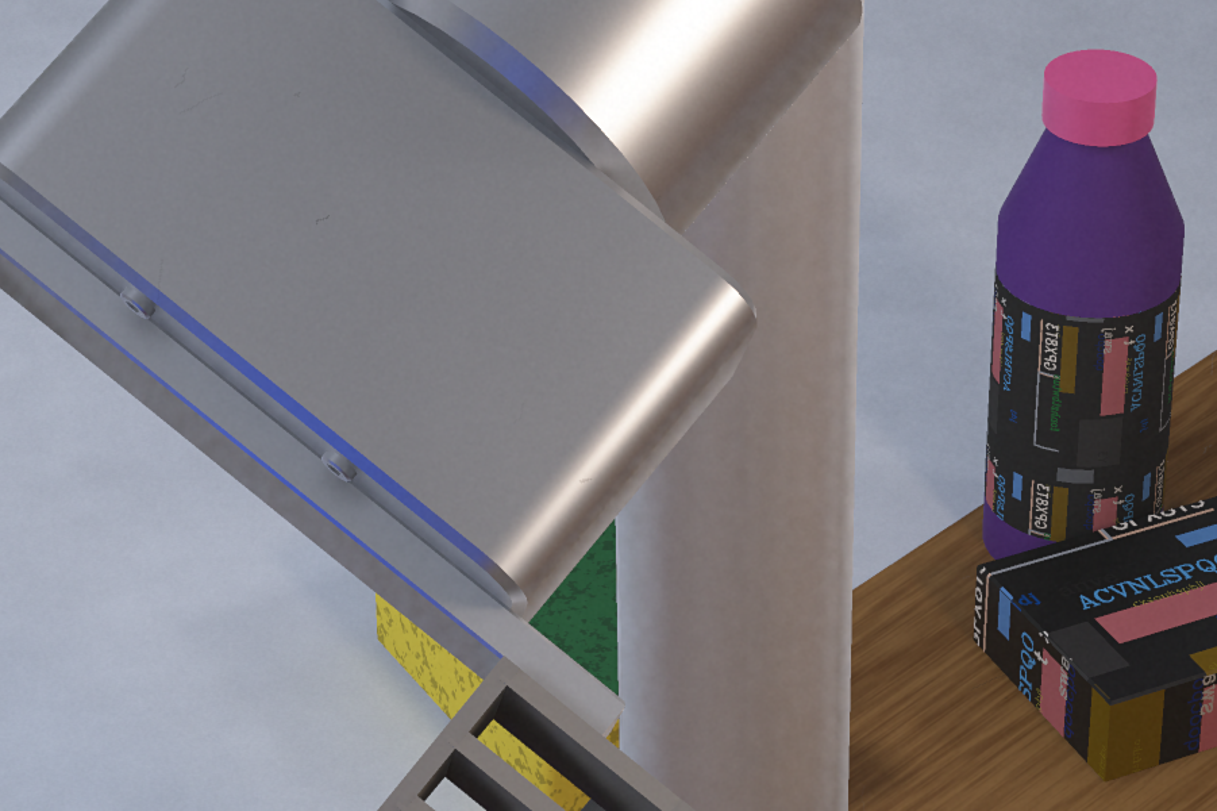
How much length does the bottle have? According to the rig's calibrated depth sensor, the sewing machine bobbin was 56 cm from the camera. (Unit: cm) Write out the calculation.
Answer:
Depth ≈ 114.2 cm
Endpoints: (1072, 537), (1101, 50)
Apparent size = √((1101 − 1072)² + (537 − 50)²) = 488 px
Focal length ≈ 4210 px
Real size = depth × apparent size / focal length = 114.2 × 488 / 4210 = 13.2 cm
